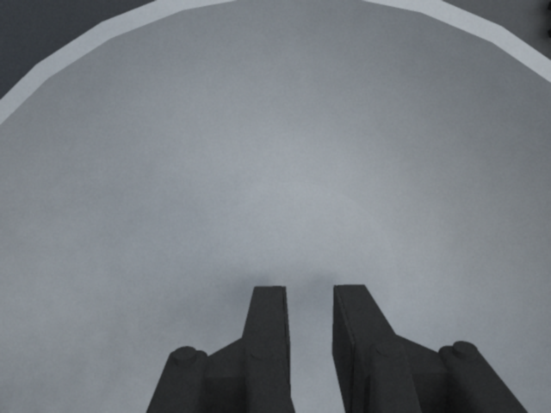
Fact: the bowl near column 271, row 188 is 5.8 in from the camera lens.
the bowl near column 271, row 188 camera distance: 5.8 in
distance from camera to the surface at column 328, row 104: 5 in
